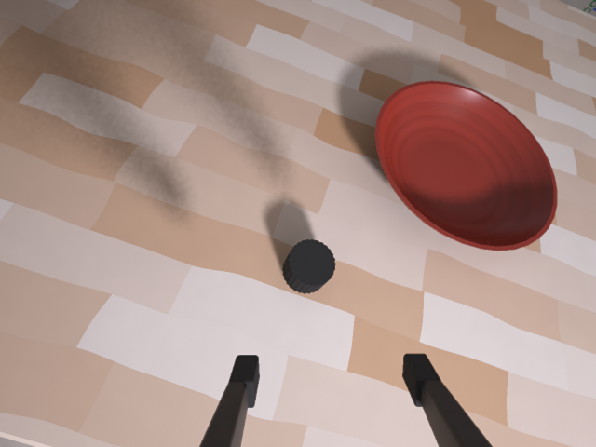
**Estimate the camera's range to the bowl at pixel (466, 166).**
27.2 centimetres

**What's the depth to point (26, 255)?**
18.2 centimetres

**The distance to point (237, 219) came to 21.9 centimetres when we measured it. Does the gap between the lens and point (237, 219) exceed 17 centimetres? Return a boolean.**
true

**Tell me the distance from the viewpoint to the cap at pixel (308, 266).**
19.6 centimetres

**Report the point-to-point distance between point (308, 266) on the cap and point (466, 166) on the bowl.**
16.4 centimetres

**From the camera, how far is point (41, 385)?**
16.3 centimetres

